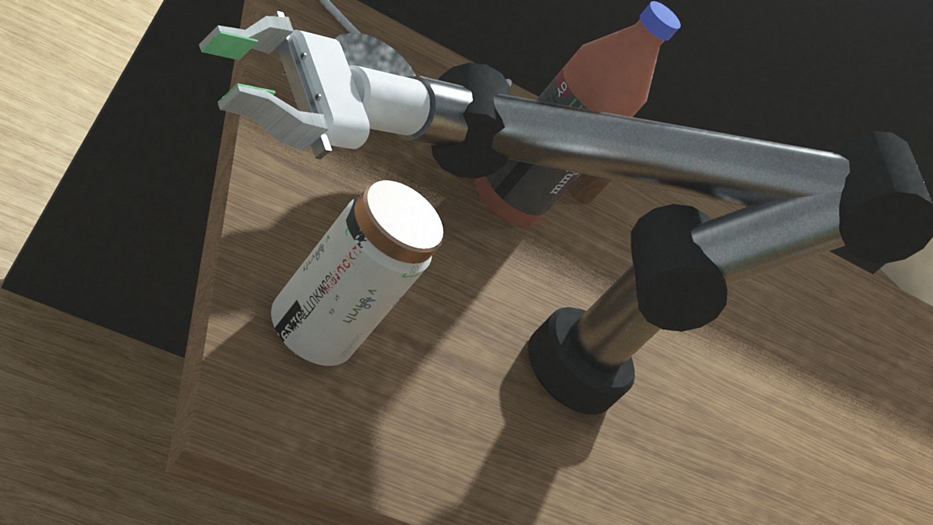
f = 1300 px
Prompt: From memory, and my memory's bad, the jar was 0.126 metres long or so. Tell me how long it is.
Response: About 0.133 metres, I think.

